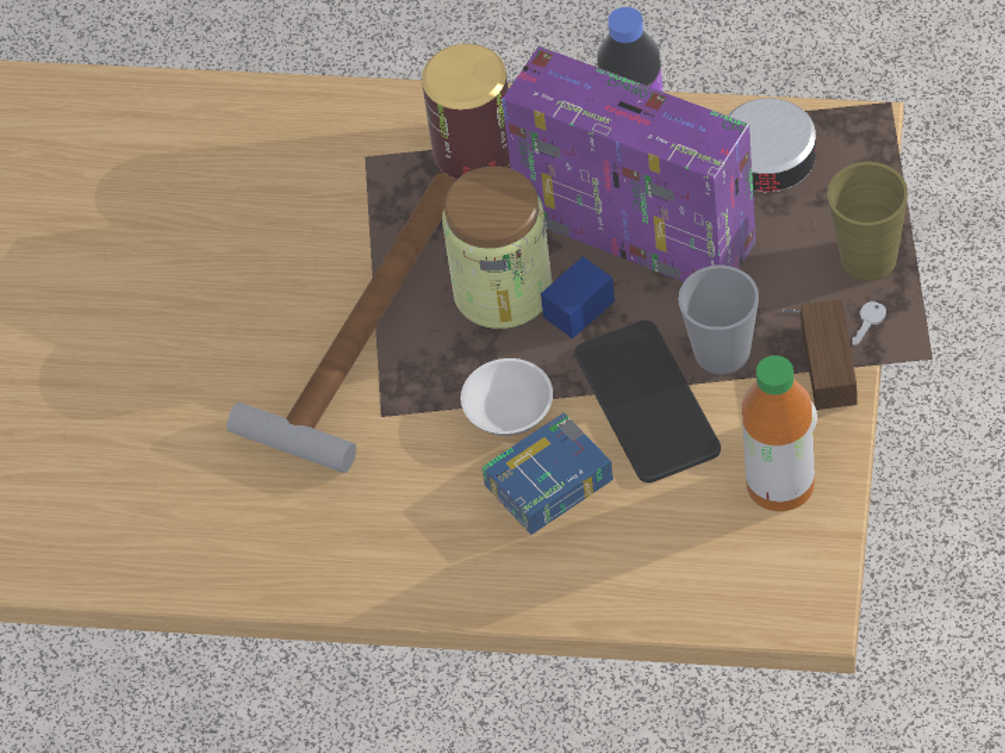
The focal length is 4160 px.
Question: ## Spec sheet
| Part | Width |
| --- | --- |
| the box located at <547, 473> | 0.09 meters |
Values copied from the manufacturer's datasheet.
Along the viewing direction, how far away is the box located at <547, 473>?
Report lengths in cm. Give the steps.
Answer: Physical size = 9.0 cm (as stated)
Edges: (502, 503), (593, 443)
Size in the image = √((593 - 502)² + (503 - 443)²) = 109 px
Distance = focal length × physical size / size in the image = 4160 × 9.0 / 109 = 343.5 cm
